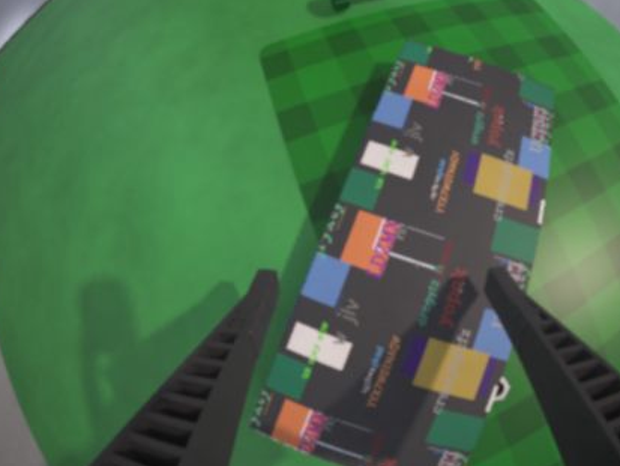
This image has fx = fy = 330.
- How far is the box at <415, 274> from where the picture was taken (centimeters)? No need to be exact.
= 15
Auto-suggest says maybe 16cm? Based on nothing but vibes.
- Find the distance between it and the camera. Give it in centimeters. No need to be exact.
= 15
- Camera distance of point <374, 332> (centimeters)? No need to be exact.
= 15
